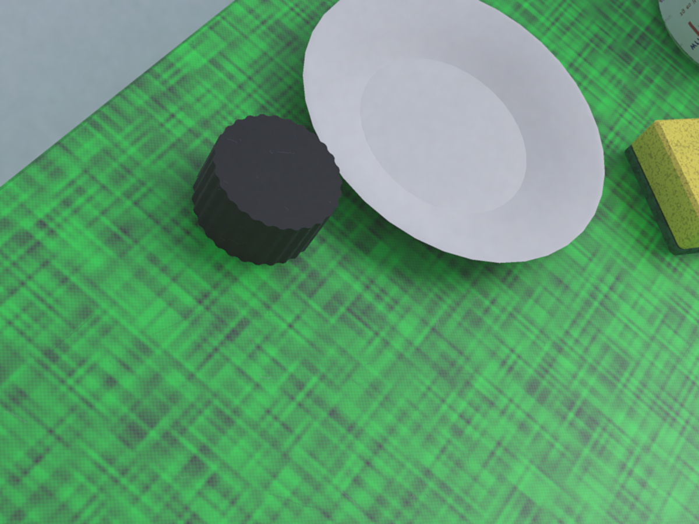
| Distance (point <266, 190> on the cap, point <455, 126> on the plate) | 5.4 in |
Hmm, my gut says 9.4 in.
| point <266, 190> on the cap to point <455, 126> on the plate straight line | 5.4 in |
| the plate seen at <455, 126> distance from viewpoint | 24.5 in |
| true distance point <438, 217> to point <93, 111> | 33 in |
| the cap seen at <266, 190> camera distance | 20.5 in |
